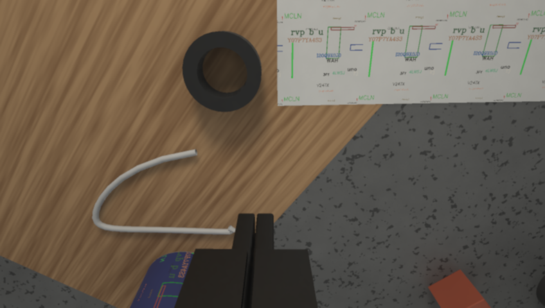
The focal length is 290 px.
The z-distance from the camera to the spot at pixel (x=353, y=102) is 0.22 meters.
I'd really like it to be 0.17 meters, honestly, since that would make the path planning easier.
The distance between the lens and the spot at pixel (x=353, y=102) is 0.22 meters.
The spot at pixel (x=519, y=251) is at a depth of 0.28 meters.
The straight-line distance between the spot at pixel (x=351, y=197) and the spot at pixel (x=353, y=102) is 0.08 meters.
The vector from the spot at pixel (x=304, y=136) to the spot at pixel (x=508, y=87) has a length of 0.15 meters.
